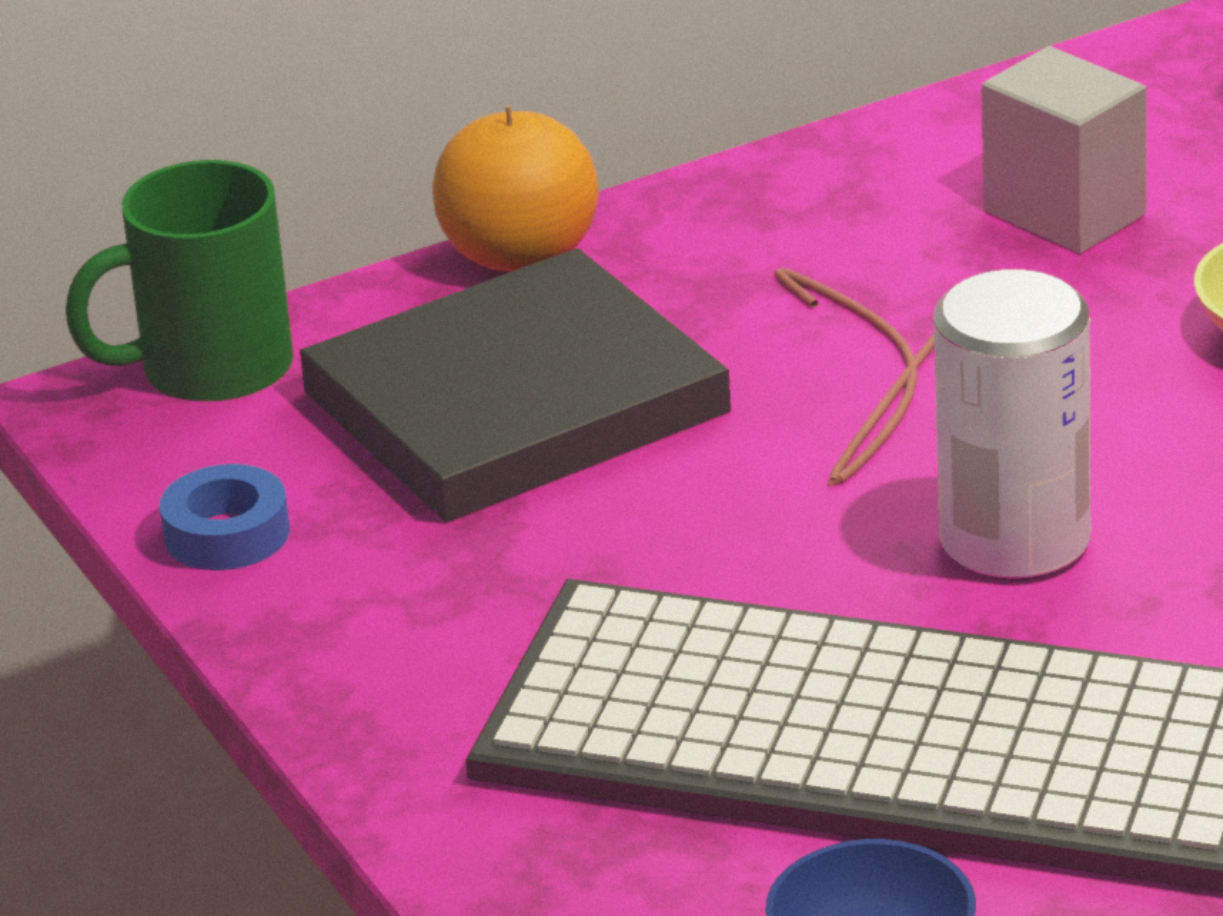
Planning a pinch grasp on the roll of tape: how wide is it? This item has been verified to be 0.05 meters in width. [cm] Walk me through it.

Actual span = 5.0 cm (from the question)
So the width is 5.0 cm.
